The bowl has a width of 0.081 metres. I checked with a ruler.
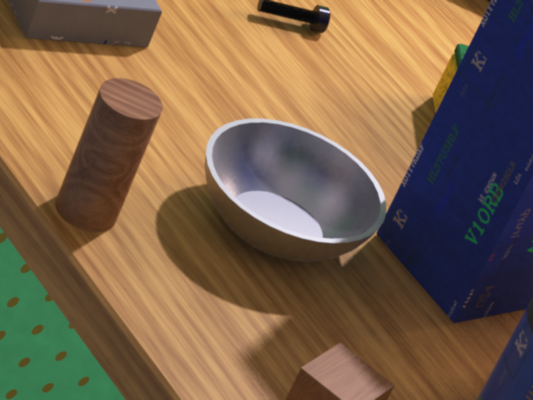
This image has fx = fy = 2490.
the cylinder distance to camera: 1.034 metres
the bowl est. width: 0.081 metres
